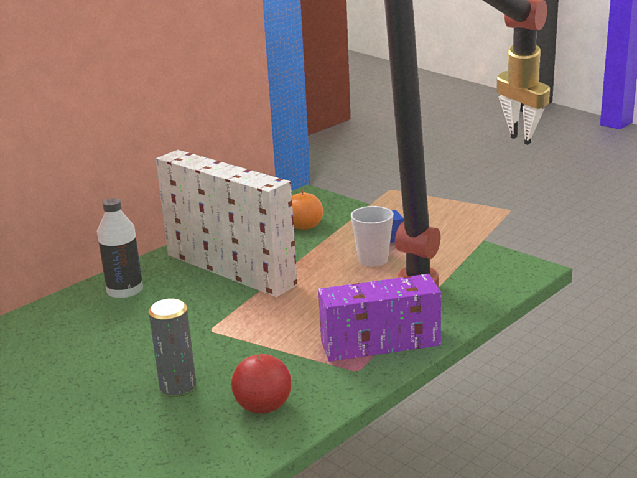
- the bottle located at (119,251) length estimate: 0.17 m
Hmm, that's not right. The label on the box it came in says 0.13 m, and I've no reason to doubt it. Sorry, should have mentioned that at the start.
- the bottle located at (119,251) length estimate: 0.13 m
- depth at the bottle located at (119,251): 1.2 m
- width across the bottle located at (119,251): 0.05 m
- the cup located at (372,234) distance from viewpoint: 1.24 m
